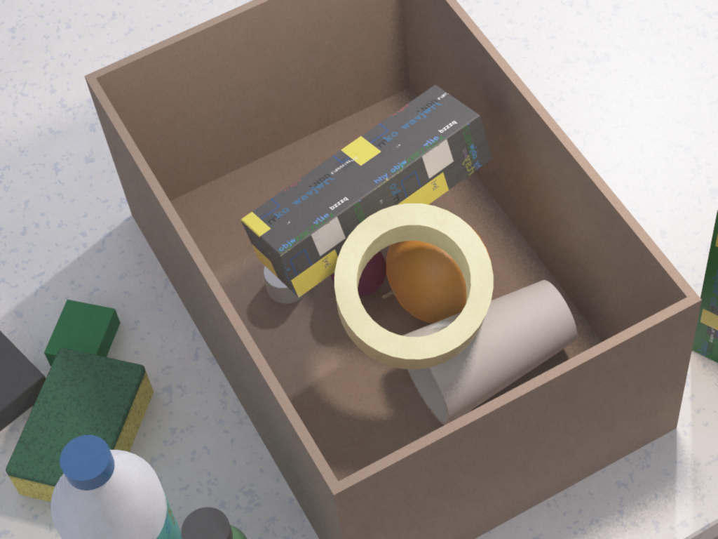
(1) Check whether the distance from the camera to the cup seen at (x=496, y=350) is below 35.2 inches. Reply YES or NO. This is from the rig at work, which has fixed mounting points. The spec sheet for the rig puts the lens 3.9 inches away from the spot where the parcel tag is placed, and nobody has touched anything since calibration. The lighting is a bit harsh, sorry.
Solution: NO
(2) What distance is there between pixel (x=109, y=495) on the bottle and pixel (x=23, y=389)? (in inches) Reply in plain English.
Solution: The 3D distance between pixel (x=109, y=495) on the bottle and pixel (x=23, y=389) comes to 9.4 inches.
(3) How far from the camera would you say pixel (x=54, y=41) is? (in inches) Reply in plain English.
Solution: The distance from the camera to pixel (x=54, y=41) is 53.6 inches.
